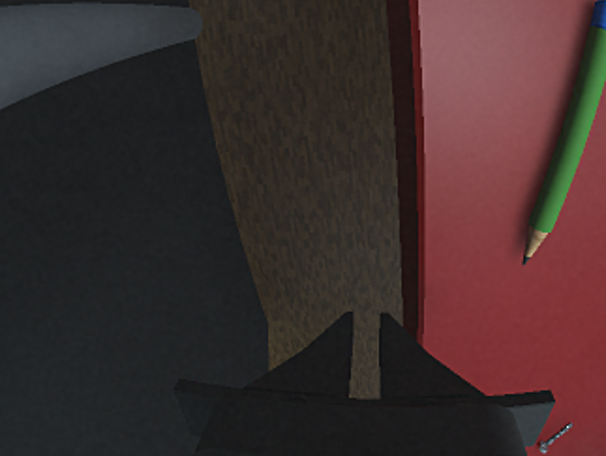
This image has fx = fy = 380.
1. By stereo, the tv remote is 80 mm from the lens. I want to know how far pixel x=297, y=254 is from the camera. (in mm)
1225 mm
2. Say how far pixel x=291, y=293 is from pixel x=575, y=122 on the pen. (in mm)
1240 mm
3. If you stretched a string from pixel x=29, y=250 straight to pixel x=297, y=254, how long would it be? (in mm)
990 mm
